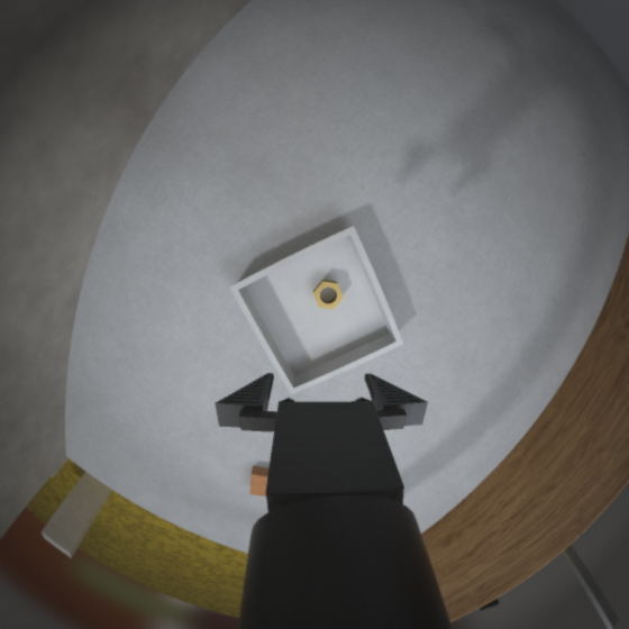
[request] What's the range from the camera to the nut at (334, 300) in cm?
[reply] 34.4 centimeters
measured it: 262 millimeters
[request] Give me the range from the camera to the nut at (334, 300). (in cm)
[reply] 26.2 centimeters
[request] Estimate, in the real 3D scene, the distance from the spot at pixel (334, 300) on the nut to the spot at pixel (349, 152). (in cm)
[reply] 14.5 centimeters
